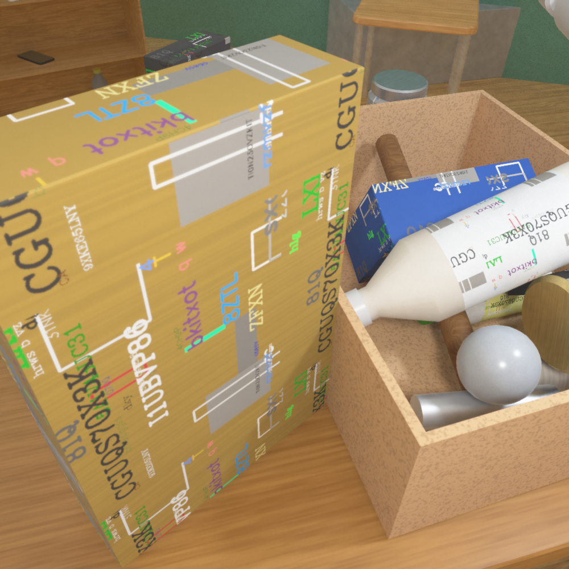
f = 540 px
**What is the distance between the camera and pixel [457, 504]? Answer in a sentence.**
I'd estimate 37cm.

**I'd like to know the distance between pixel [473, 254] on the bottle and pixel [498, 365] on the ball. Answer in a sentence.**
I'd say 7.7cm.

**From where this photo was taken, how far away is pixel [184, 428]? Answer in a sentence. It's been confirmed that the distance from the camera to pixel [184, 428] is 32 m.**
It looks closer to 31.9cm, so I'd double-check that 32 m.

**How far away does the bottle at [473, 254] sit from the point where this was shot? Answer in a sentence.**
Its depth is about 37.6cm.

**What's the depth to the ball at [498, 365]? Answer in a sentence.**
I'd estimate 36.1cm.

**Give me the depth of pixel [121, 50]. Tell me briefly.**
Looks like 221.7cm.

